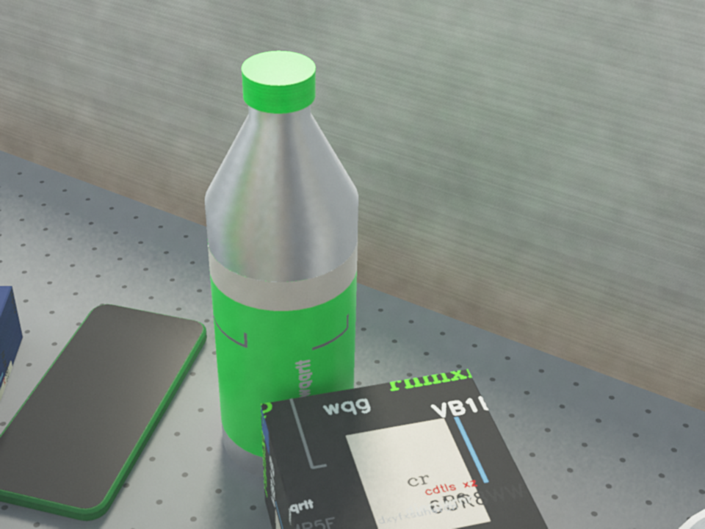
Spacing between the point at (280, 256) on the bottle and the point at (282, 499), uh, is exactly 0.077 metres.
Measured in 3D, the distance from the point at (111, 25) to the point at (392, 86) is 0.165 metres.
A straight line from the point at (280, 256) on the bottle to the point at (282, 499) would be 0.077 metres long.
